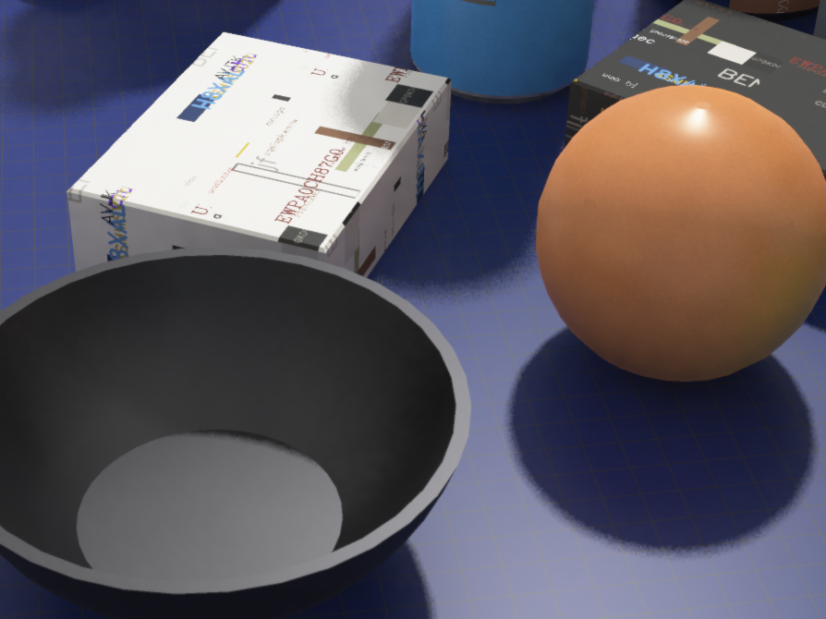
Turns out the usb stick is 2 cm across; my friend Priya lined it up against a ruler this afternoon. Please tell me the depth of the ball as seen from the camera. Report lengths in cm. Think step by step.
Actual size ~ 6.5 cm
Opposite edges: (580, 338), (791, 127)
Apparent size = sqrt((791 - 580)**2 + (338 - 127)**2) = 298 px
Focal length ~ 1740 px
Distance = focal length * actual size / apparent size = 1740 * 6.5 / 298 = 38.0 cm
